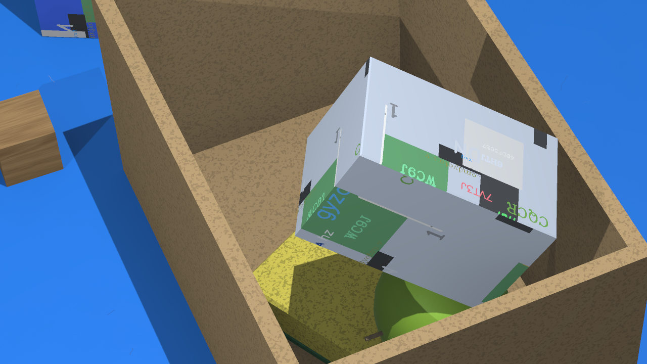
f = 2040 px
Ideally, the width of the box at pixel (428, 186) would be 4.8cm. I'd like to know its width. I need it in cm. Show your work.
Depth ≈ 106.0 cm
Edge pixels: (395, 276), (467, 99)
Apparent size = √((467 − 395)² + (276 − 99)²) = 191 px
Physical size = depth × apparent size ÷ focal length = 106.0 × 191 ÷ 2040 = 9.9 cm
